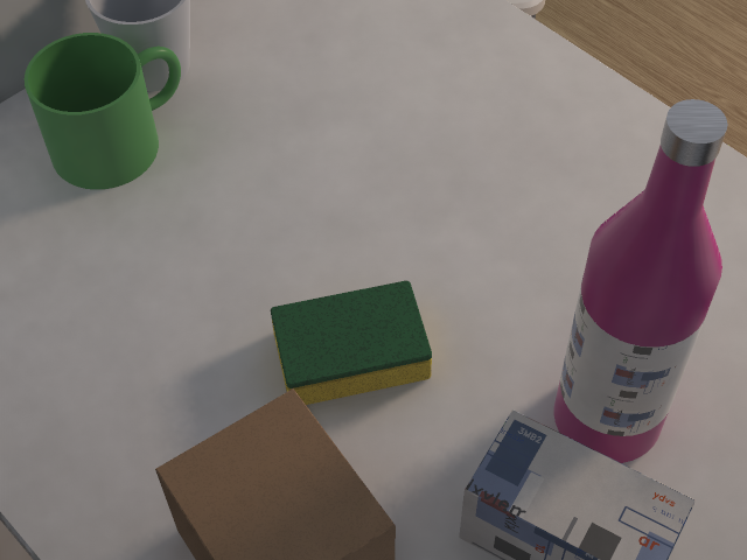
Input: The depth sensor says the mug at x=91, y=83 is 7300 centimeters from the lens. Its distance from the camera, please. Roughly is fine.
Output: That 7300 centimeters doesn't fit this picture. I'd estimate 98 centimeters.
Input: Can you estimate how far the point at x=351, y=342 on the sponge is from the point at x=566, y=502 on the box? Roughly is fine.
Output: 20 centimeters
